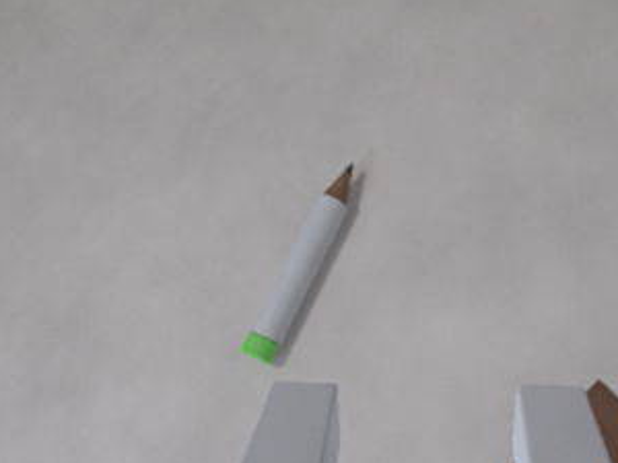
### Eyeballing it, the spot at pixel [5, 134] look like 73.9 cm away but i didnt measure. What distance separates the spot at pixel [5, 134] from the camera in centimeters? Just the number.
53.7

